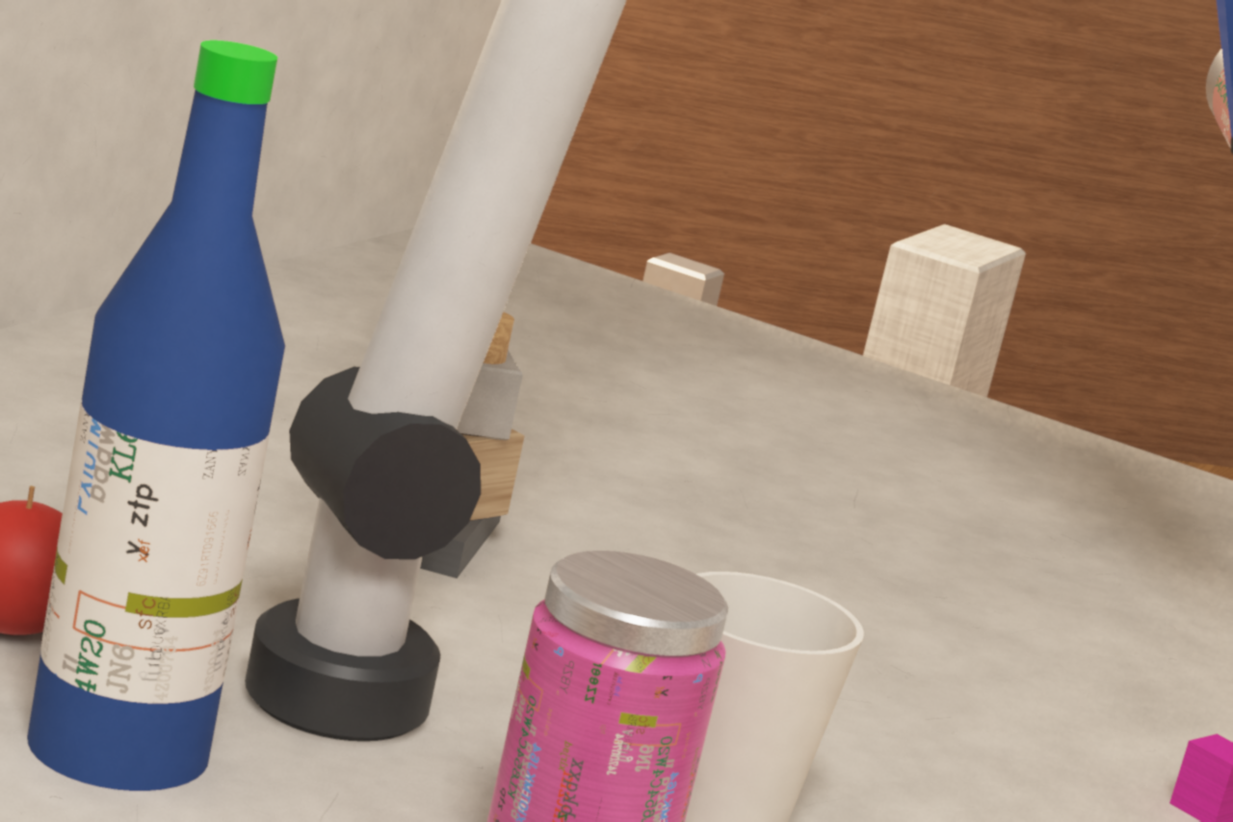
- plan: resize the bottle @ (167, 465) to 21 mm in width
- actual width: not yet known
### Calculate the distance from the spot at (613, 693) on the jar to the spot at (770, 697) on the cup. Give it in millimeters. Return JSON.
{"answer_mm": 129}

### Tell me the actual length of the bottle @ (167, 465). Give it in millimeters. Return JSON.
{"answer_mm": 305}

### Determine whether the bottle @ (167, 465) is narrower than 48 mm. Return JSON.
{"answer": false}

